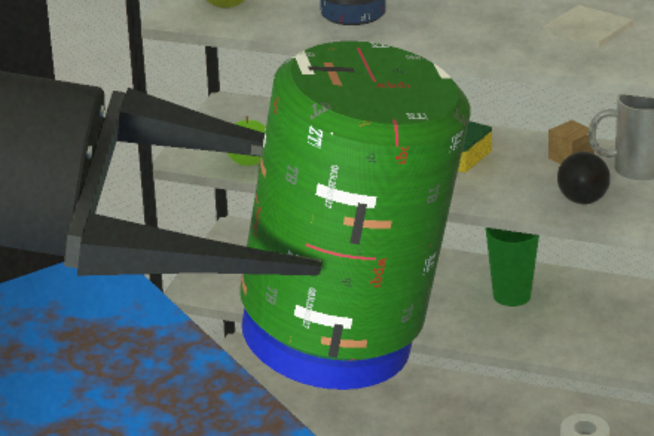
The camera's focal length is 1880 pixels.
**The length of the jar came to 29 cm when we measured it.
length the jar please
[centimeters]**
29 cm

